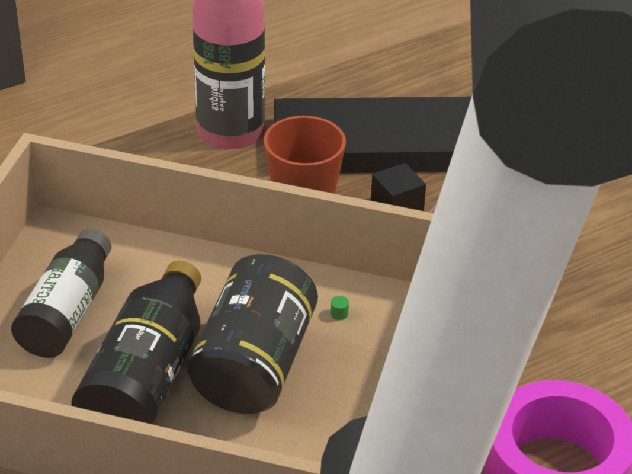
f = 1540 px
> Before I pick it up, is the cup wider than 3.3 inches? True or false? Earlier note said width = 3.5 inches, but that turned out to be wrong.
false
